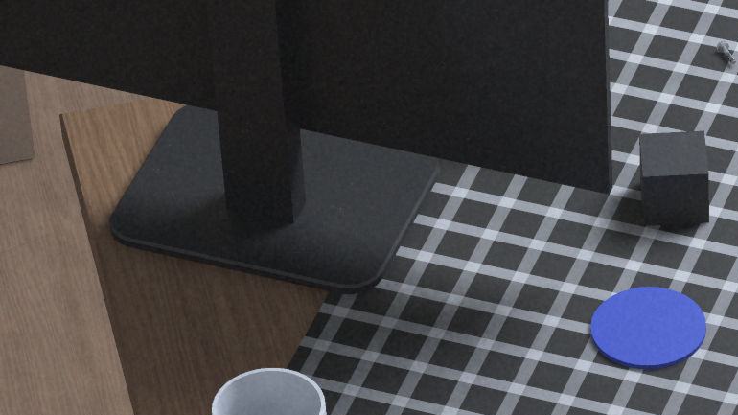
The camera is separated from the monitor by 3.71 m.
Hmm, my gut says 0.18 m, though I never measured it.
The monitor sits 3.71 m from the camera.
